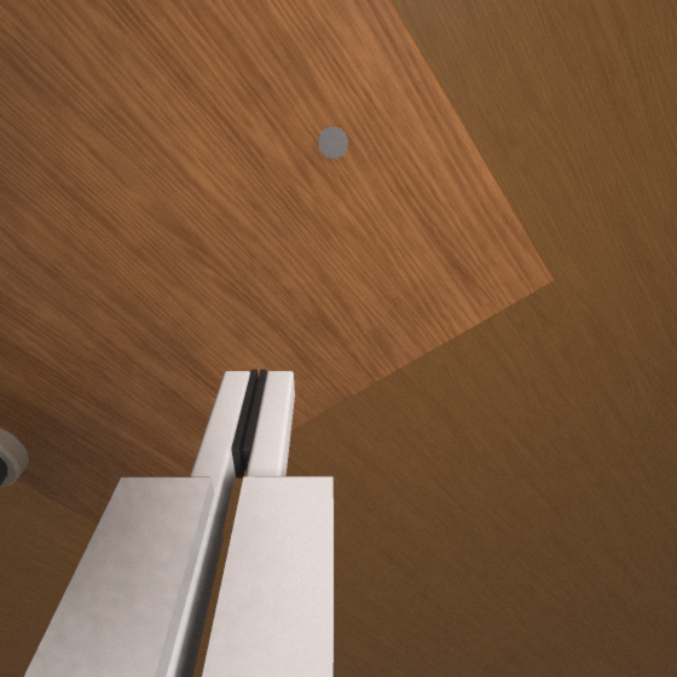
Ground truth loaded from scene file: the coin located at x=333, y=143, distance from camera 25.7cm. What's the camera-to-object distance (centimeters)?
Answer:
25.7cm
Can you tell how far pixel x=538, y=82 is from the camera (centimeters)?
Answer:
about 72.7cm
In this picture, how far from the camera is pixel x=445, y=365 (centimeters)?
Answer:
about 104.7cm
